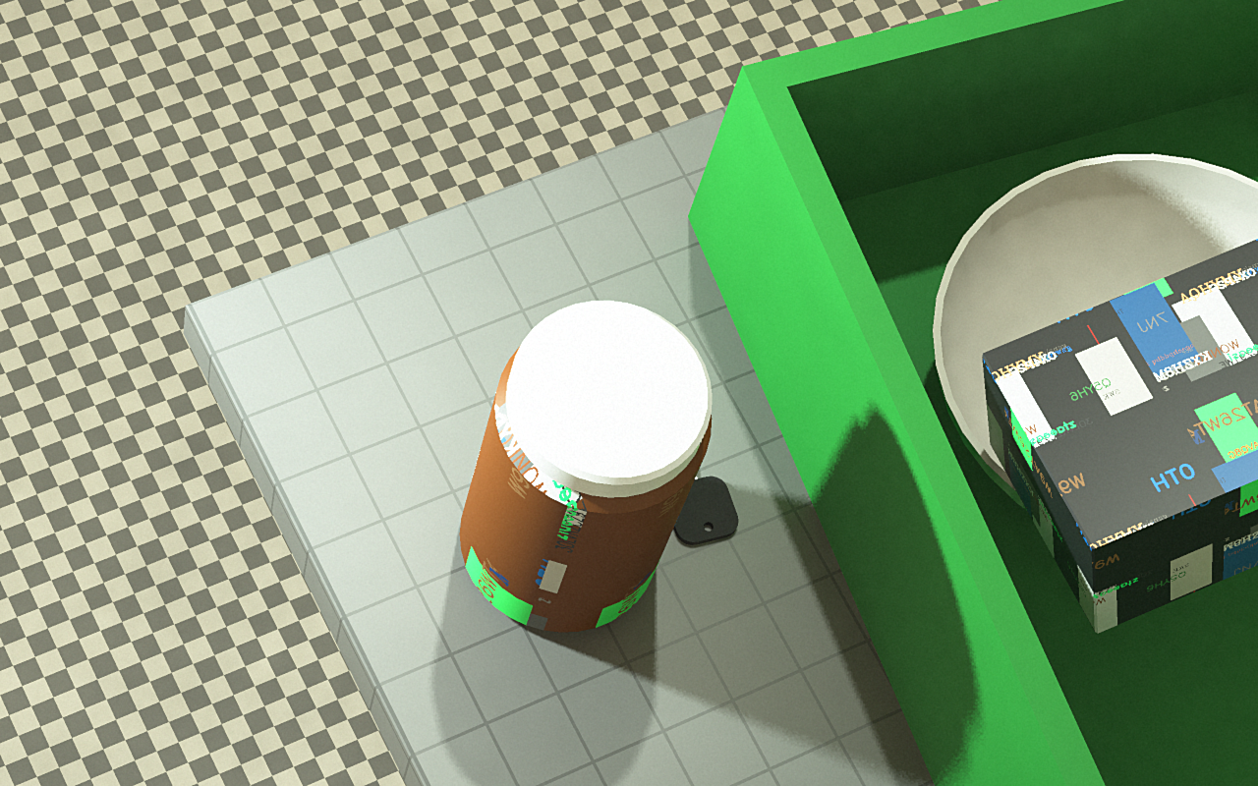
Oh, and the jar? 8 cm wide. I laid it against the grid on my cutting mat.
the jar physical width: 8 cm
